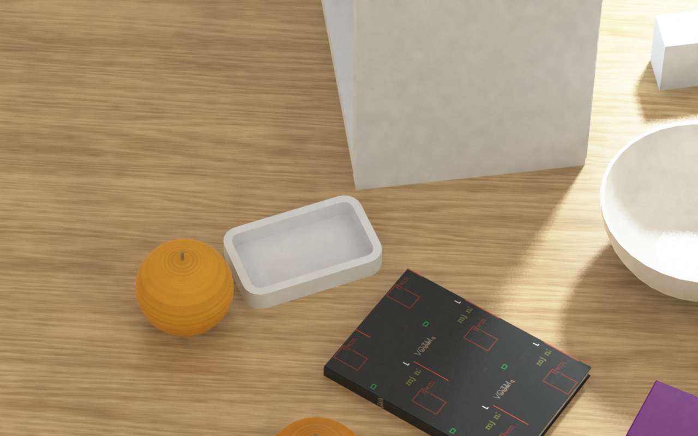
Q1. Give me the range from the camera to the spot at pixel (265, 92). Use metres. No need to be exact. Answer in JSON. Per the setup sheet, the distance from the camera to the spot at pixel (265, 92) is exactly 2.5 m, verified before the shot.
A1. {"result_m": 2.5}

